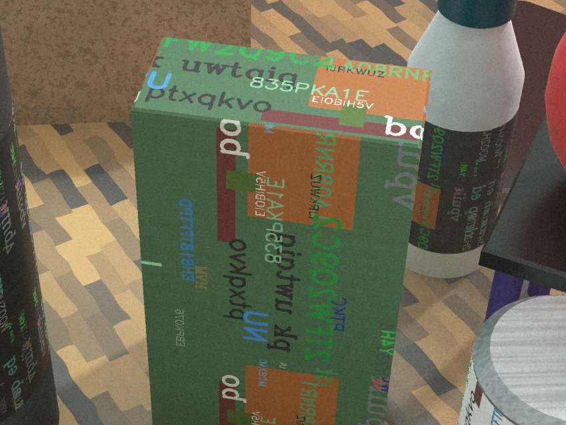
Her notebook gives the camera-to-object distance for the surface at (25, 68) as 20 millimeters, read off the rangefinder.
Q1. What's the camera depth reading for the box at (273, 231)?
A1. around 381 millimeters

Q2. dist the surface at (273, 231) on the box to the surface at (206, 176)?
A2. around 29 millimeters

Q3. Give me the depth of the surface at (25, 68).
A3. That 20 millimeters doesn't fit this picture. I'd estimate 581 millimeters.

